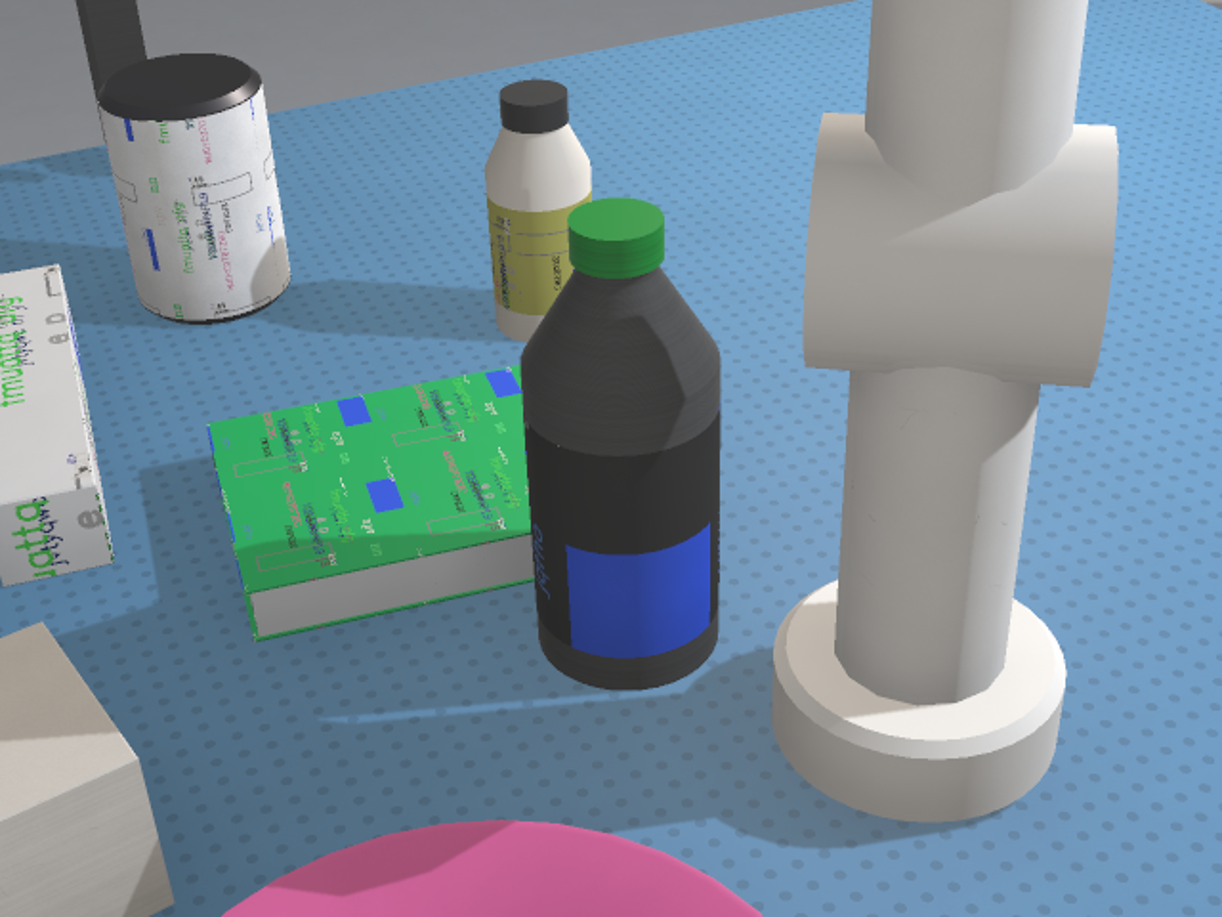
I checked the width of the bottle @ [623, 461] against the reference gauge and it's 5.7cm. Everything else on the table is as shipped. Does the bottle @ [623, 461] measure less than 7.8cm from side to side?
Yes.
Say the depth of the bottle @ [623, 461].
Approx. 49.3cm.
